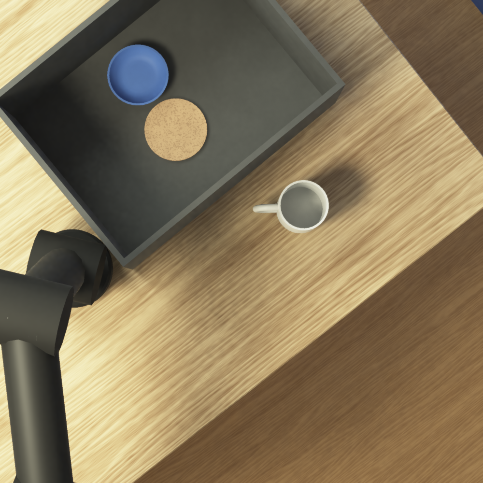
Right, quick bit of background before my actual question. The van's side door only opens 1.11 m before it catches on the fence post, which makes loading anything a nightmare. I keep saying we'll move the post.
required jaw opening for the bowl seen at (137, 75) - 0.09 m
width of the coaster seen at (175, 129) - 0.09 m
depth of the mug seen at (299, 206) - 1.91 m
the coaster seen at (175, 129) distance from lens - 1.91 m
